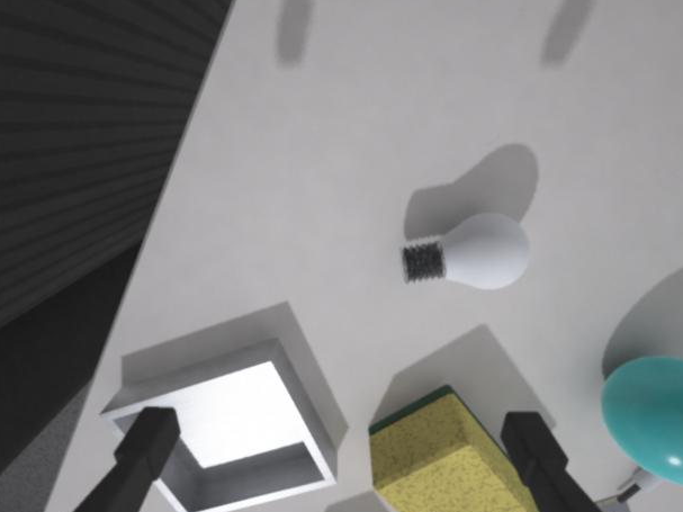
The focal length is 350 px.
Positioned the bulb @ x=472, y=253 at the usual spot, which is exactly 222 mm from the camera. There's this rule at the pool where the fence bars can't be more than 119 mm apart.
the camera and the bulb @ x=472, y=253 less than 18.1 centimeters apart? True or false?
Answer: false
